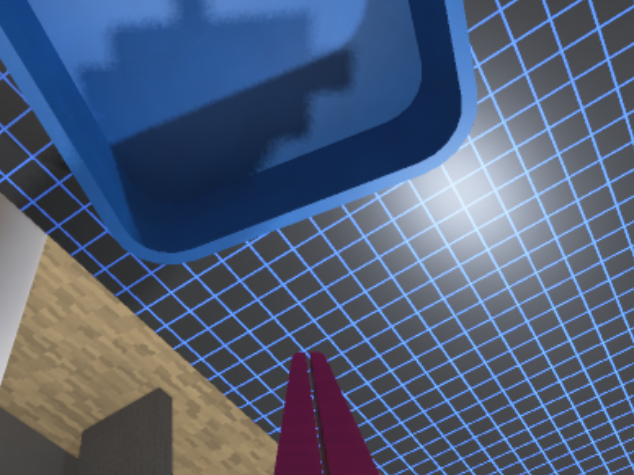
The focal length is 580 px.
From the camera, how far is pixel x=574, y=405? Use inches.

roughly 20.5 in

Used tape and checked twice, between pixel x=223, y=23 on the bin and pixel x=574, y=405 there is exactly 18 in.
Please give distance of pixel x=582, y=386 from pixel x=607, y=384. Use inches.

roughly 0.9 in

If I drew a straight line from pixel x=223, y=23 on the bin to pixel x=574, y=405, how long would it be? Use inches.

18 in

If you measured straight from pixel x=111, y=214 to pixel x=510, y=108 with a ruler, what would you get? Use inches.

roughly 9.6 in

